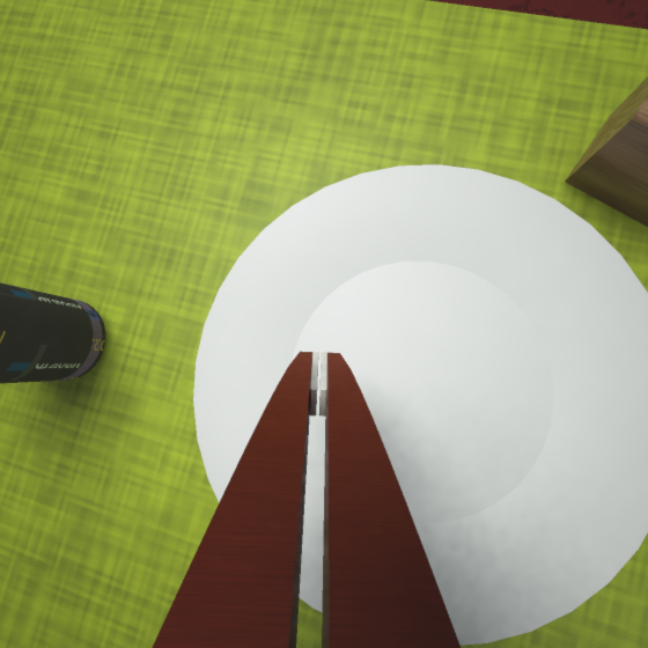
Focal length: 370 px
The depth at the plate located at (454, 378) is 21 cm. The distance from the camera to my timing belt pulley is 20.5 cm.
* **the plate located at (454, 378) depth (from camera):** 21 cm
